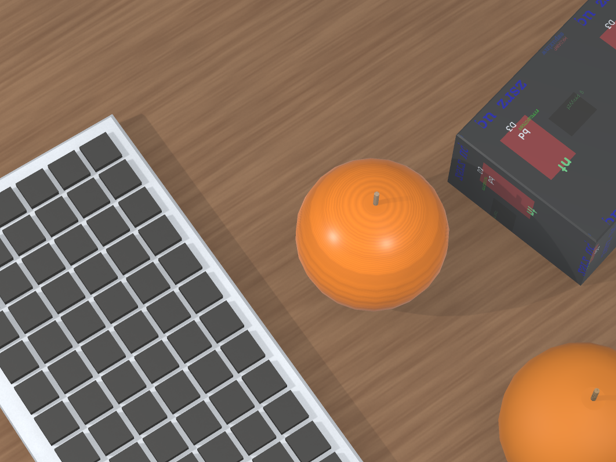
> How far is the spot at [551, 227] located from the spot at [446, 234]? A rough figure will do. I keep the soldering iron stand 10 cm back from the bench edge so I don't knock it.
Looks like 6 cm.
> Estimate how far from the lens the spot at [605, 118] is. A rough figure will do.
About 96 cm.
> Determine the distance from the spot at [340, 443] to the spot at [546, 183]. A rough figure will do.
16 cm or so.
